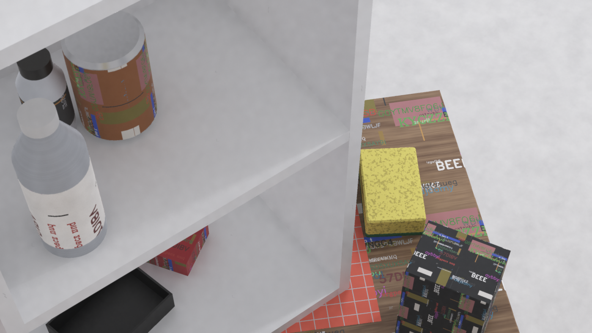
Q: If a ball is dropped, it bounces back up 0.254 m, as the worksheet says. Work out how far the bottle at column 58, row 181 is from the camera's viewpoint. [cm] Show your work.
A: True size ≈ 5.9 cm
Endpoints: (22, 189), (91, 164)
Apparent size = √((91 - 22)² + (189 - 164)²) = 73 px
Focal length ≈ 1060 px
Distance from the camera = focal length · true size / apparent size = 1060 · 5.9 / 73 = 85.7 cm
